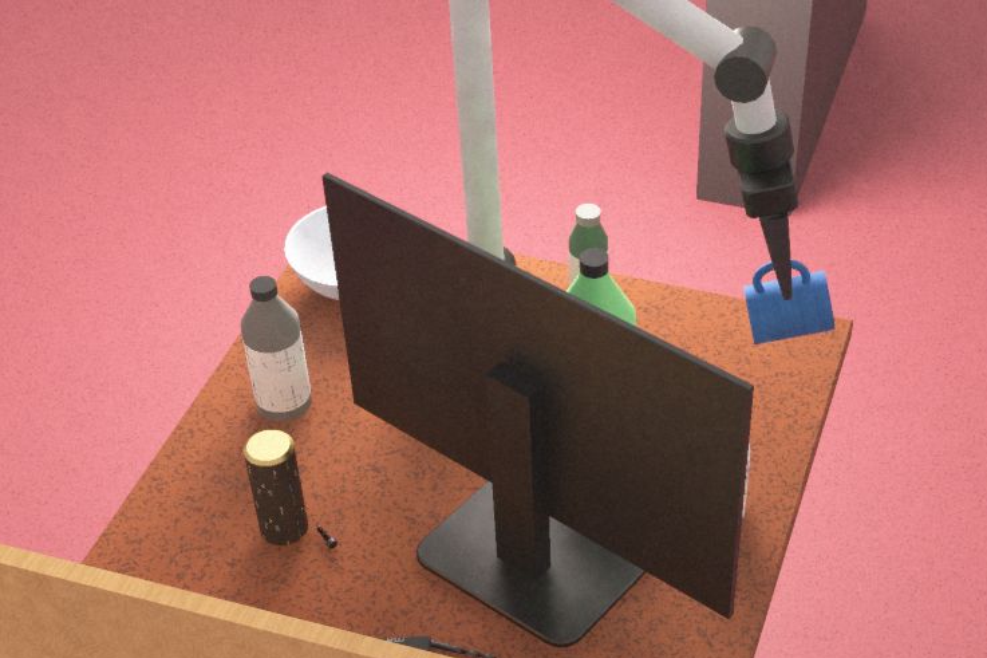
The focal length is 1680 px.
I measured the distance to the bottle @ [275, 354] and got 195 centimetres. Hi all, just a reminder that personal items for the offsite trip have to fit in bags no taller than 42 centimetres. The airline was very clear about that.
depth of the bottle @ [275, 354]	195 centimetres
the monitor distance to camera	169 centimetres
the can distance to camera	181 centimetres
